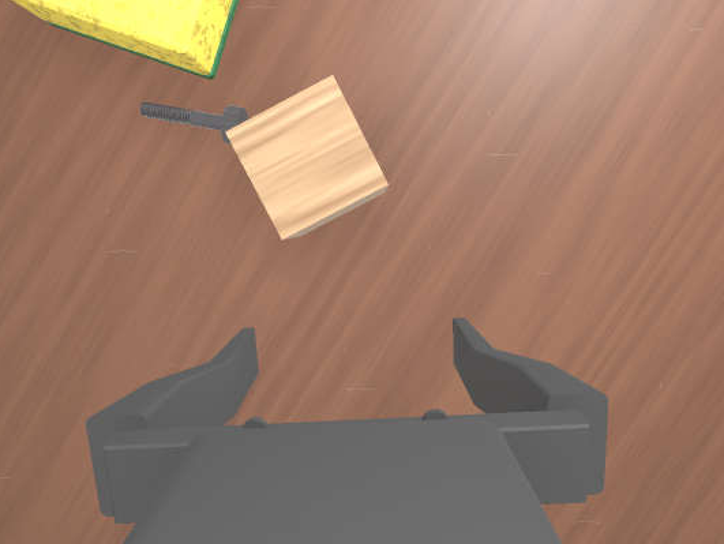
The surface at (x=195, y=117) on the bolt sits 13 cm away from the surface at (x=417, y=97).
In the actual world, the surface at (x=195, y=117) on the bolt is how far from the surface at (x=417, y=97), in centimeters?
13 cm
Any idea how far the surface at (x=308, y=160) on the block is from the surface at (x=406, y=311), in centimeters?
11.5 cm
